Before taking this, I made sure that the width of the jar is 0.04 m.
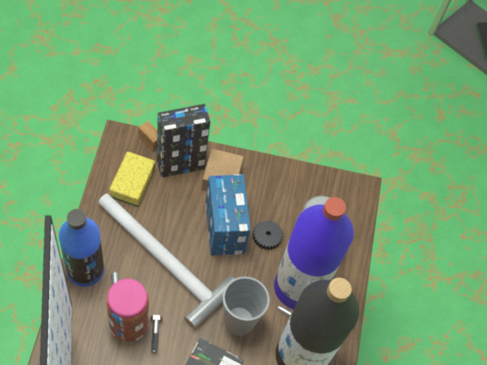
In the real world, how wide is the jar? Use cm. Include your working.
Real size = 4.0 cm (your figure)
No estimate is needed, so the answer is 4.0 cm.
